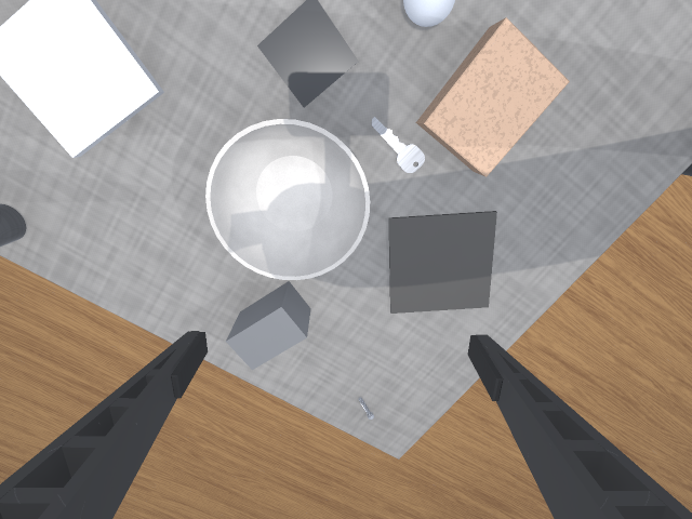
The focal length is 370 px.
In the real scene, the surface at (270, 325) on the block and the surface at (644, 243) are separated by 1.537 metres, point to point.
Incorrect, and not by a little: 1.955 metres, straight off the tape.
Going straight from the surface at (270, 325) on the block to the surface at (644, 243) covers 1.955 metres.
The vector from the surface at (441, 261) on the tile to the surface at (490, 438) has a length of 2.099 metres.
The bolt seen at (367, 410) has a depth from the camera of 0.463 metres.
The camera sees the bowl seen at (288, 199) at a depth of 0.366 metres.
